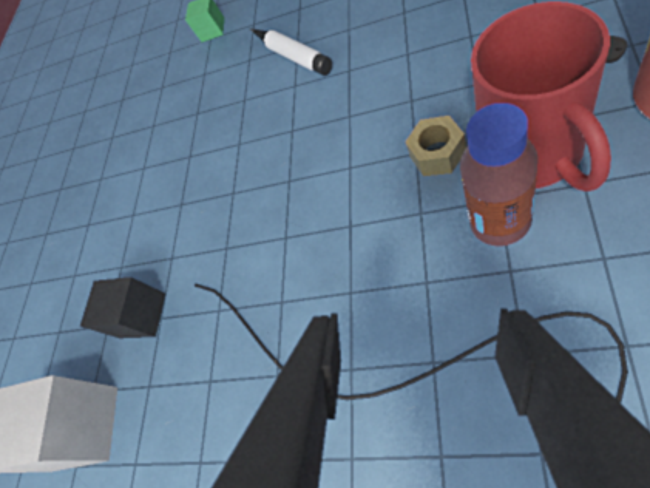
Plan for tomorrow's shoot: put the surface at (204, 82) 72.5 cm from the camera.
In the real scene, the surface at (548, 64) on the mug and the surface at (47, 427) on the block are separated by 41.6 cm, point to point.
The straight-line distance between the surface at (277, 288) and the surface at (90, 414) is 16.7 cm.
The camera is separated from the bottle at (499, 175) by 22.3 cm.
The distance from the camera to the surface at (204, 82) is 50 cm.
